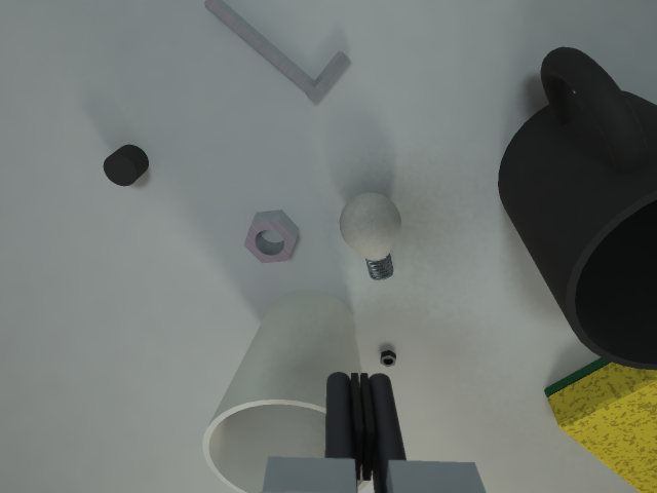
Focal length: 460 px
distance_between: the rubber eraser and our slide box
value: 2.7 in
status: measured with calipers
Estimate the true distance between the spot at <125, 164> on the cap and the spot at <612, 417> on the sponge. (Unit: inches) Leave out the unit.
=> 12.4
